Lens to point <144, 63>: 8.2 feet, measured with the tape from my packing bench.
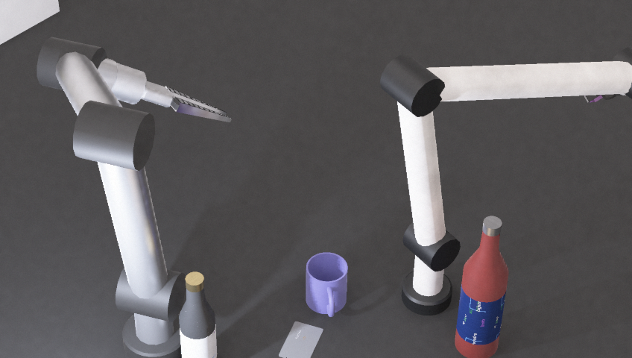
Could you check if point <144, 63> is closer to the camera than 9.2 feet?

yes

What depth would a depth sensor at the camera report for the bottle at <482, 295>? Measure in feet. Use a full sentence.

The range from the camera to the bottle at <482, 295> is 6.4 feet.

